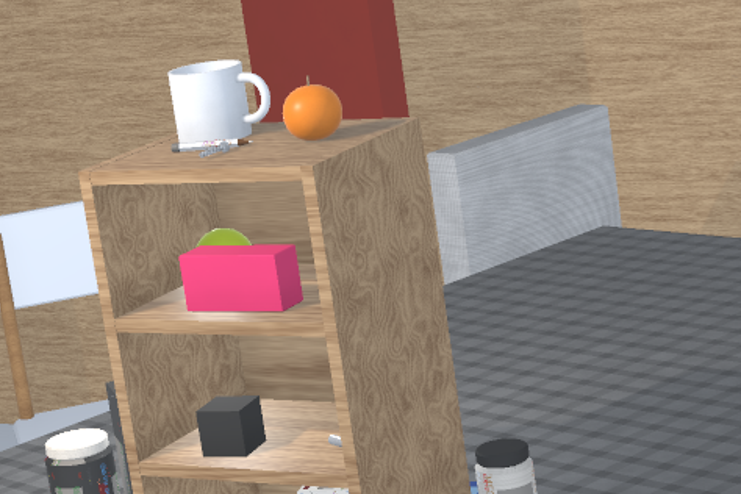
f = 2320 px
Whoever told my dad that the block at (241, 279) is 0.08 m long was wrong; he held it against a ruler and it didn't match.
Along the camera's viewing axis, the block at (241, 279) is 2.41 m out.
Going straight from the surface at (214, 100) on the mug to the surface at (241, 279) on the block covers 0.2 m.
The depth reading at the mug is 2.48 m.
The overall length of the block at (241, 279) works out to 0.13 m.
